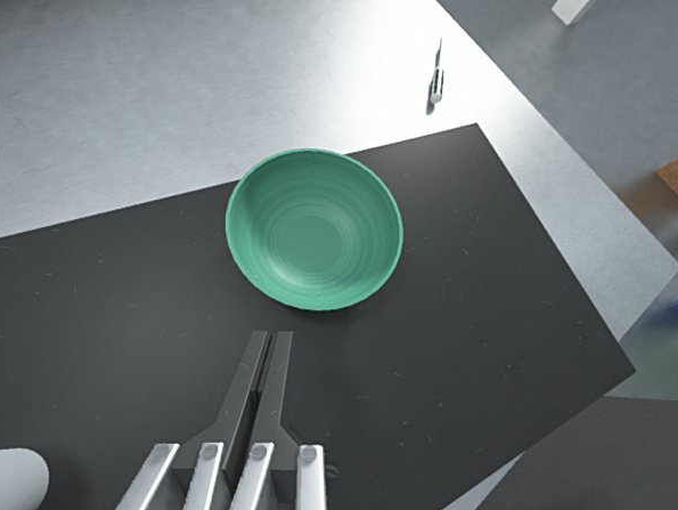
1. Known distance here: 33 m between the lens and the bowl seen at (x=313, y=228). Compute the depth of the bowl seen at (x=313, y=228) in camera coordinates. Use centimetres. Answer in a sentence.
I think there's been a mix-up: it looks like 33 cm, not 33 m.
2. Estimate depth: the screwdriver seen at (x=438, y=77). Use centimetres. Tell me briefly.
Roughly 44 cm.
